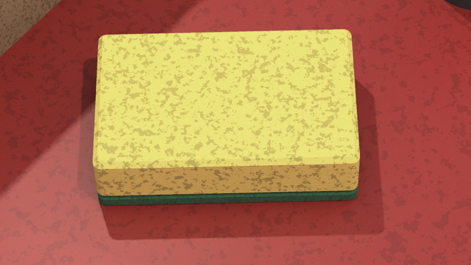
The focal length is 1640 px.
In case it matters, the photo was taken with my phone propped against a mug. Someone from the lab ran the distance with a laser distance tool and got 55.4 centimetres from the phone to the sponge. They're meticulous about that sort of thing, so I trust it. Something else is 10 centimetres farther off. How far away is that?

65.4 centimetres.

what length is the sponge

8.8 centimetres.

